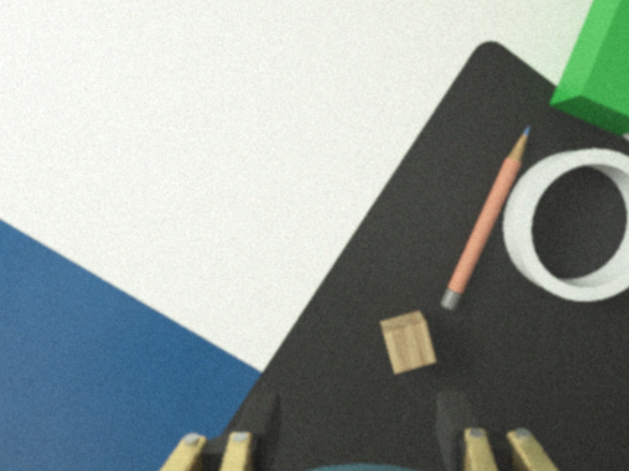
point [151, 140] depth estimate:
12 in
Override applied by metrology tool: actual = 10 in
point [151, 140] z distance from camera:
10 in
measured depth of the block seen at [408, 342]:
9.3 in
